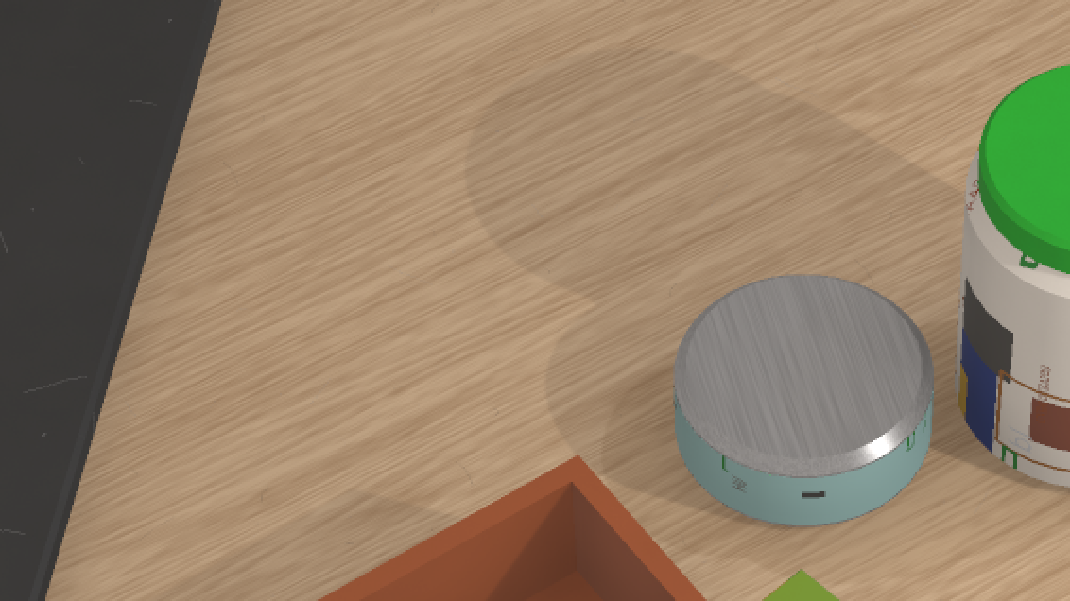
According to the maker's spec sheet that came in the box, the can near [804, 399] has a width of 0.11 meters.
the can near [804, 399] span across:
0.11 meters
